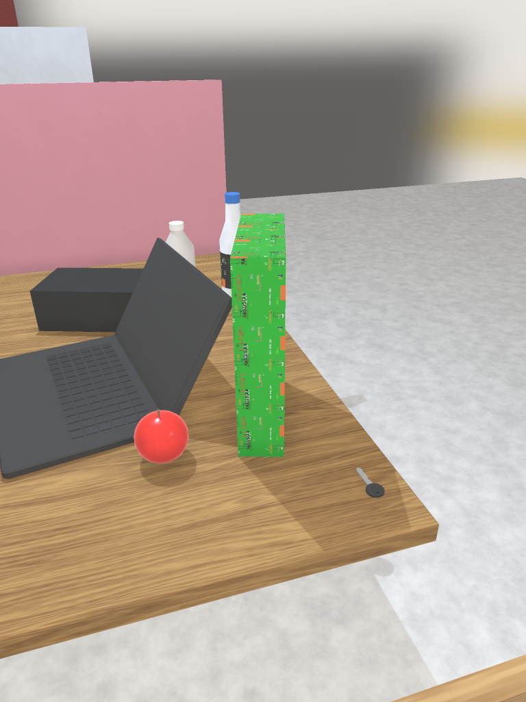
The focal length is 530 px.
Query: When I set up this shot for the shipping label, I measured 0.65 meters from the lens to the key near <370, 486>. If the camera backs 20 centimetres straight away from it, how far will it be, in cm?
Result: 85 centimetres
